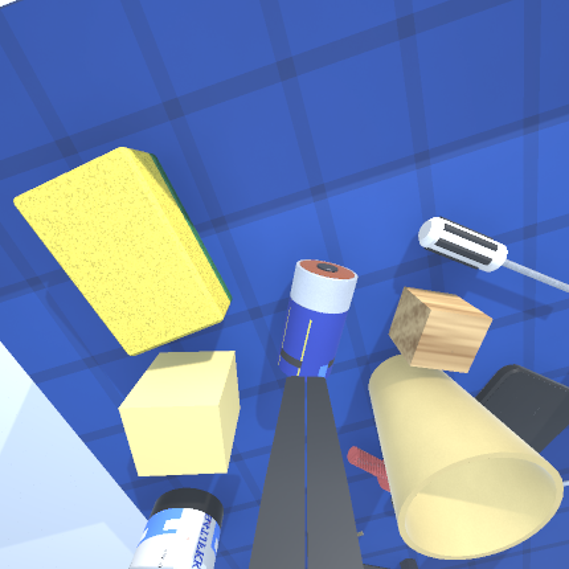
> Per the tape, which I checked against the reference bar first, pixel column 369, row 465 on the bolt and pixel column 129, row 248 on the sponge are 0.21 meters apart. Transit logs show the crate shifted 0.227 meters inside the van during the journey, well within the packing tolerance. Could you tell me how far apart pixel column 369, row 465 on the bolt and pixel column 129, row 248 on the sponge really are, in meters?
0.21 meters
